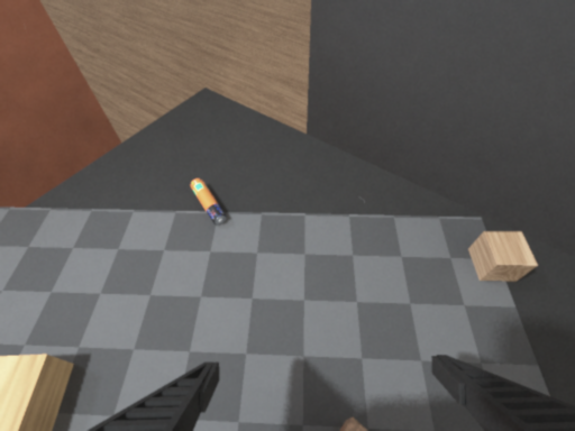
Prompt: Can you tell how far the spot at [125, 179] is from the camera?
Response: Approximately 273 millimetres.

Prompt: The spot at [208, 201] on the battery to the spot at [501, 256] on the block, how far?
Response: Approximately 199 millimetres.

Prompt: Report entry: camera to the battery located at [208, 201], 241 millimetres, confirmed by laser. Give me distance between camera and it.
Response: 241 millimetres.

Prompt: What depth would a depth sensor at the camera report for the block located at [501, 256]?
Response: Approximately 194 millimetres.

